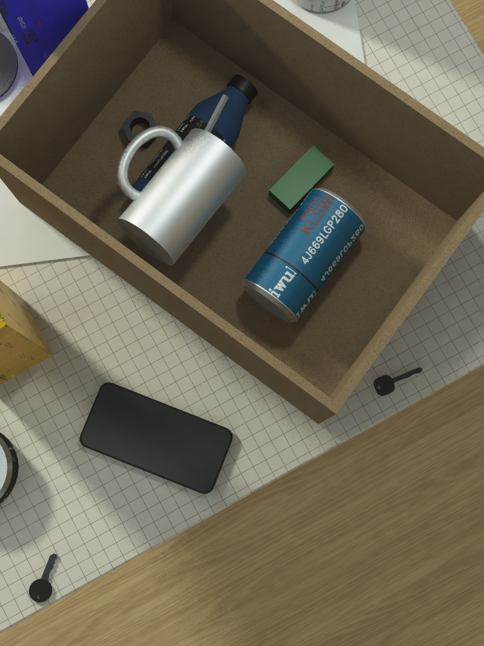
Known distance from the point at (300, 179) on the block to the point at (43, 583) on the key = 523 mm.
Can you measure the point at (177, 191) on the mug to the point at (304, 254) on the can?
I get 151 mm.
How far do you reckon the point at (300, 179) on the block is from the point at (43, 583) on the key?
Straight line: 523 mm.
